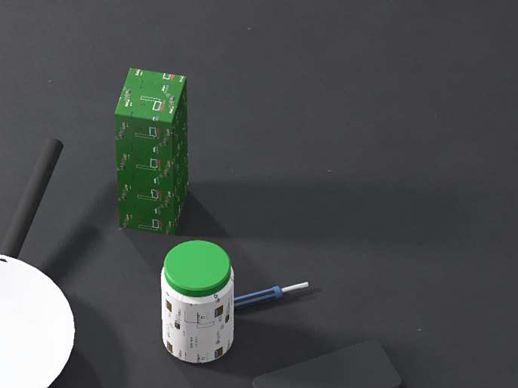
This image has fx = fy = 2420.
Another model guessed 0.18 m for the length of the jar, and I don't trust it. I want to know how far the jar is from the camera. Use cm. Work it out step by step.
Actual size ≈ 13.9 cm
Edge pixels: (197, 241), (197, 362)
Apparent size = 362 − 241 = 121 px
Depth = focal length × actual size / apparent size = 2420 × 13.9 / 121 = 278.0 cm
